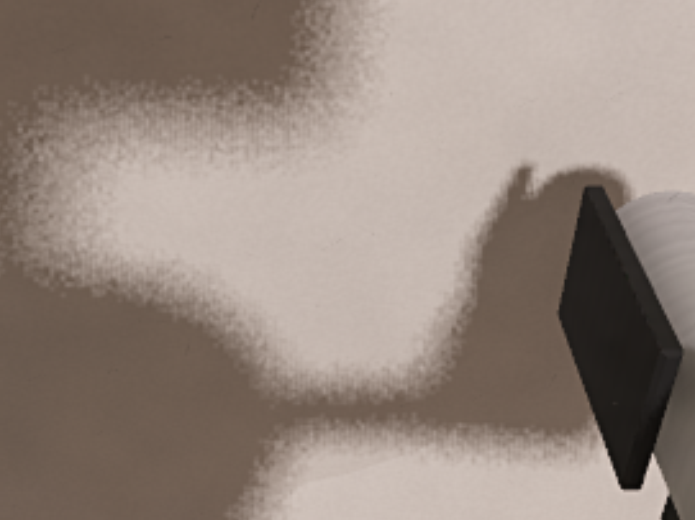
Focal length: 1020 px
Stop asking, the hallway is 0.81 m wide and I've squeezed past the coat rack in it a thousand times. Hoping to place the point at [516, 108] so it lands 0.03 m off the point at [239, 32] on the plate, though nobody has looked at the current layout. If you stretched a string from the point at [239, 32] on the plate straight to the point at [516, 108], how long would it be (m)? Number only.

0.04

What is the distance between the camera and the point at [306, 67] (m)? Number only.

0.11

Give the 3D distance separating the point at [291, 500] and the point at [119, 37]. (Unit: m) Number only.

0.09

